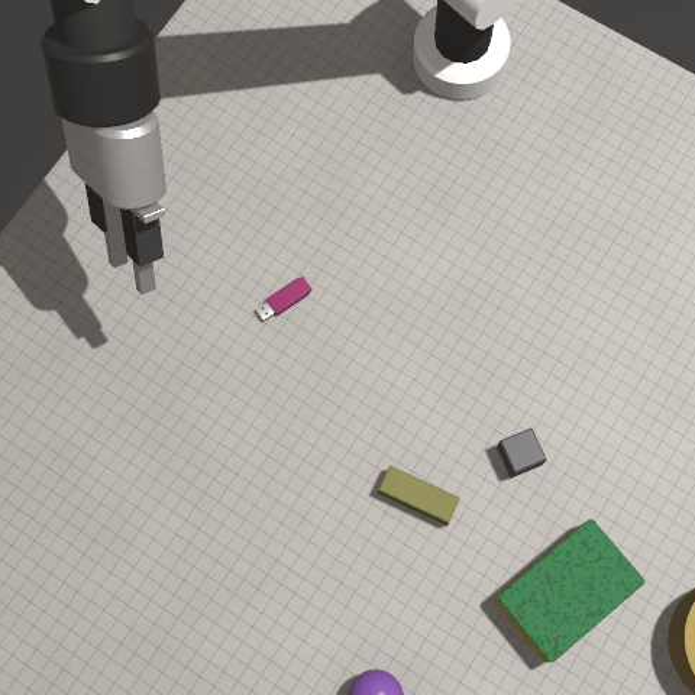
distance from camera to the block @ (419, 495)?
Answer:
0.859 m
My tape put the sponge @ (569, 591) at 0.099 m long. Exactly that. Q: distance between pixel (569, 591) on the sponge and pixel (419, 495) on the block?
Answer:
0.136 m
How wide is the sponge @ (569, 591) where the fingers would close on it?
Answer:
0.061 m
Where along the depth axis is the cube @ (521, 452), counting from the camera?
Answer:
0.856 m
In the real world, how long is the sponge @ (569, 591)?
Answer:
0.099 m
